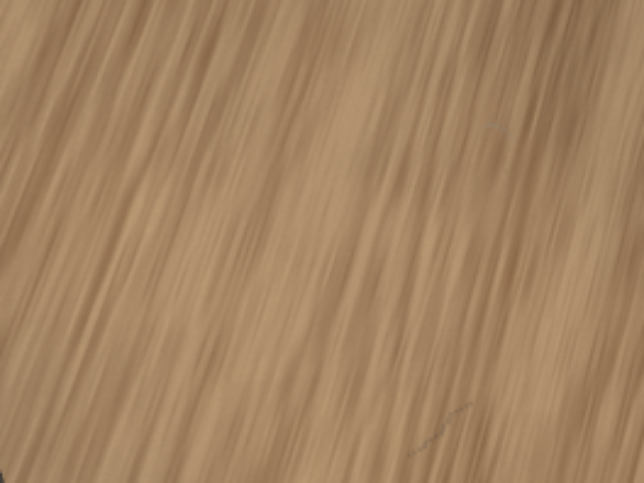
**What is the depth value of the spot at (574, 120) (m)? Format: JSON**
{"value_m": 0.194}

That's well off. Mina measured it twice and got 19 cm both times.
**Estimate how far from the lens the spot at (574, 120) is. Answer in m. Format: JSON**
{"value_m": 0.19}

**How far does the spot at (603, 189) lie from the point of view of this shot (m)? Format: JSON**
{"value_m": 0.187}

